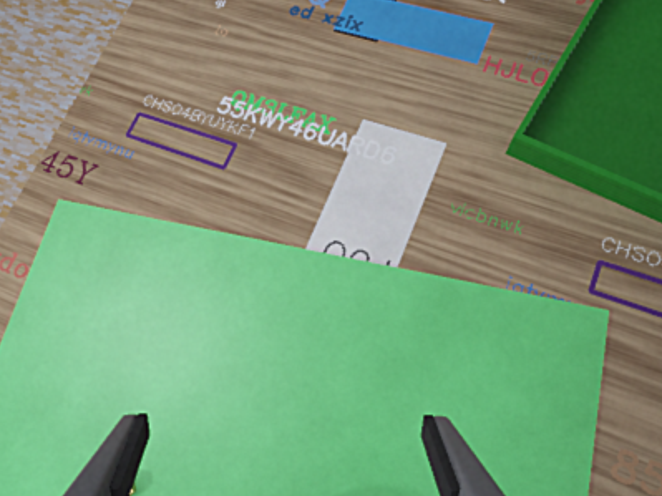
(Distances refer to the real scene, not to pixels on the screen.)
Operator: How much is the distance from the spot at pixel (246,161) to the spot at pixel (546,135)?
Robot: About 23.5cm
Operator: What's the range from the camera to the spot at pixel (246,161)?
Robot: About 43.8cm
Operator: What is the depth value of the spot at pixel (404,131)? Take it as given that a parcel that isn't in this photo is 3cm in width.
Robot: About 43.5cm
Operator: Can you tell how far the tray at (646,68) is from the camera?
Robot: About 43.4cm
